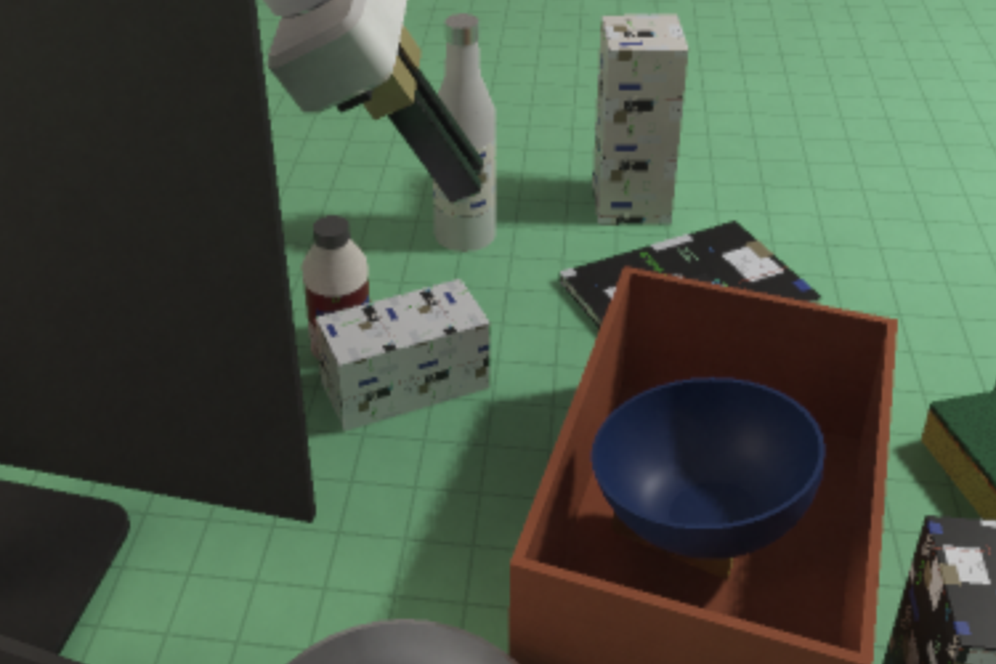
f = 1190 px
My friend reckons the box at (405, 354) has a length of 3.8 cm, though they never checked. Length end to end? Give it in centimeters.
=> 13.8 cm
